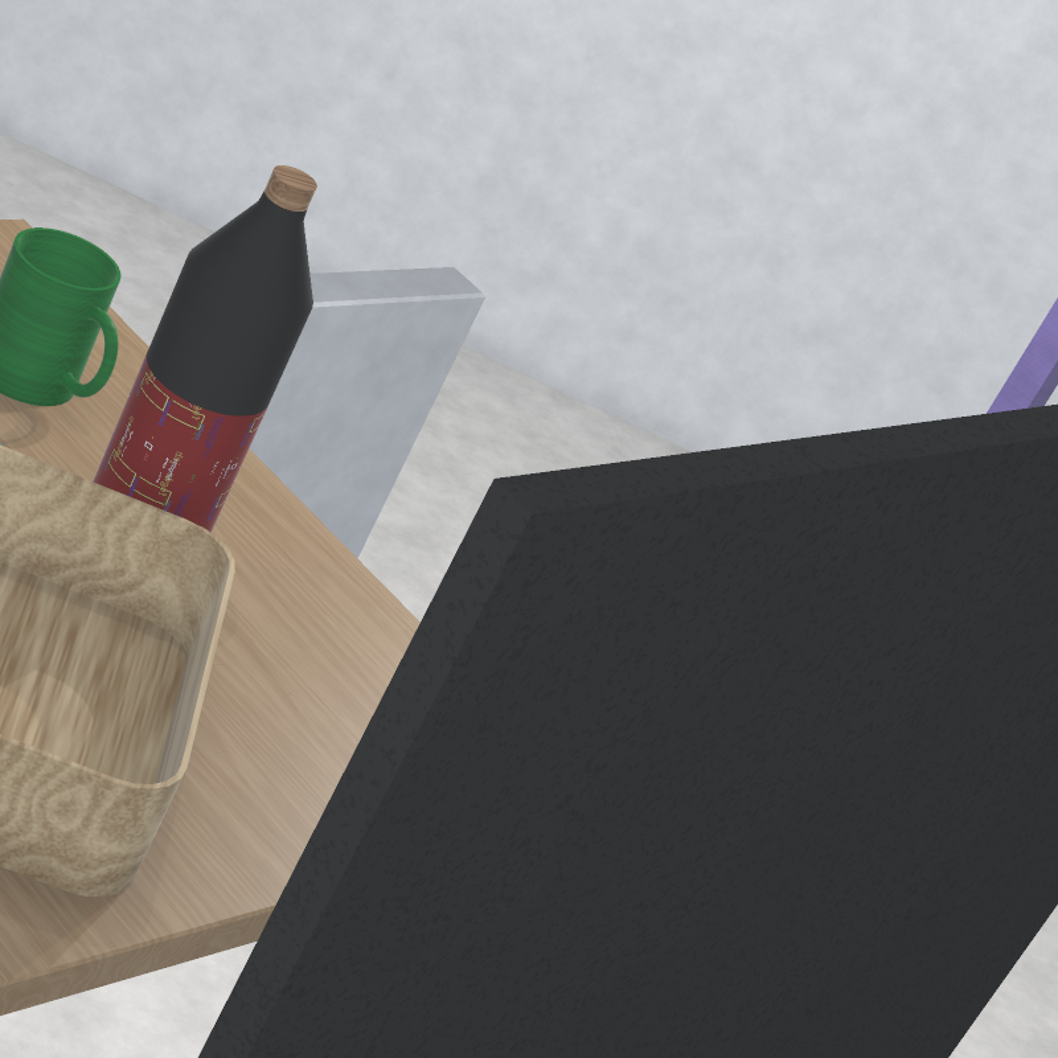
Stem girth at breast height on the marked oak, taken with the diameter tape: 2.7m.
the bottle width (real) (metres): 0.09
